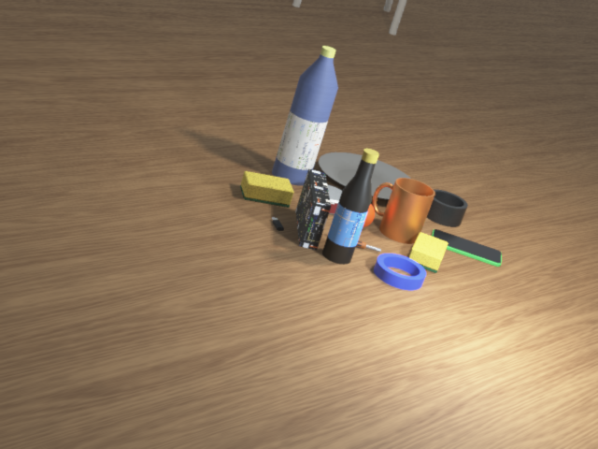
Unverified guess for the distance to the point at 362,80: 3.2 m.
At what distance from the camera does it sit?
3.26 m
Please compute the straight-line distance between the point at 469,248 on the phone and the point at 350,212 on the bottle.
0.4 m
